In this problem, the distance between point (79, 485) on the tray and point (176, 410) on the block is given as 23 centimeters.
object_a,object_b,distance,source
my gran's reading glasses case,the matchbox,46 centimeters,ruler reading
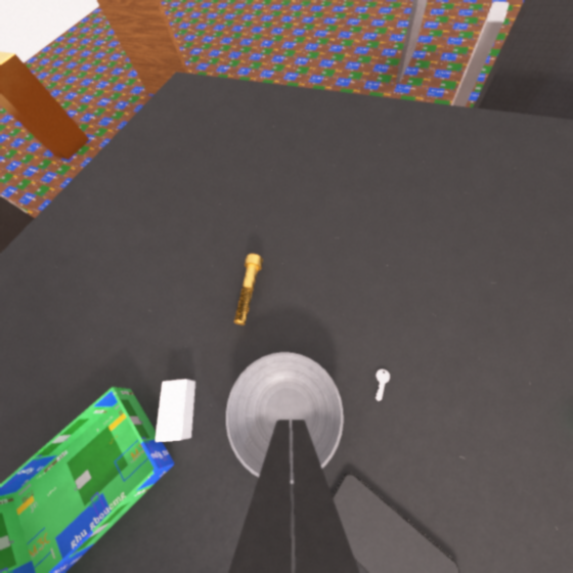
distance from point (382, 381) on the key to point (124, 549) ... 53 centimeters
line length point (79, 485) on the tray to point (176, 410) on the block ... 23 centimeters
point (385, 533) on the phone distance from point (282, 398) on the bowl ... 25 centimeters
